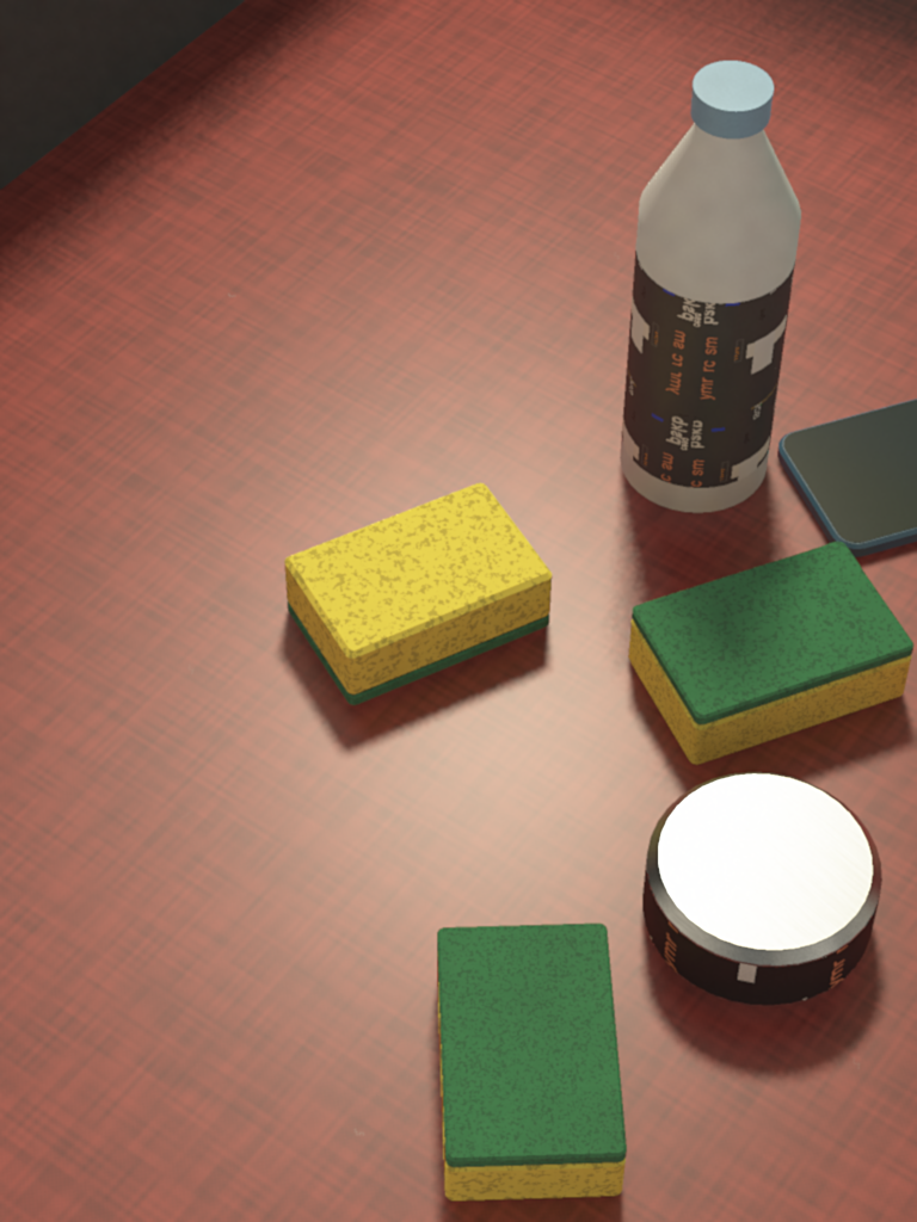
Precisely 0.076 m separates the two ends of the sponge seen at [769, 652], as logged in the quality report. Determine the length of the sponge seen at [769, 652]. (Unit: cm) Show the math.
Actual span = 7.6 cm, as given
Answer: 7.6 cm
